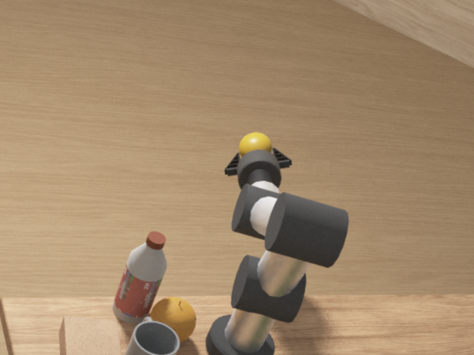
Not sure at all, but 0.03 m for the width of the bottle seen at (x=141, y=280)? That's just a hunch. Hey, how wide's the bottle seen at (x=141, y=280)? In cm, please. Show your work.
Depth ≈ 143.0 cm
Endpoints: (124, 270), (160, 283)
Apparent size = √((160 - 124)² + (283 - 270)²) = 38 px
Focal length ≈ 880 px
True size = depth × apparent size / focal length = 143.0 × 38 / 880 = 6.2 cm
